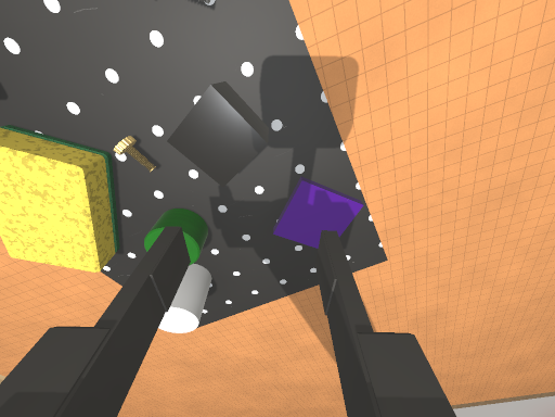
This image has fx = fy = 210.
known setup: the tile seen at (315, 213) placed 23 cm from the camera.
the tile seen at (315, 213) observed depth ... 23 cm.
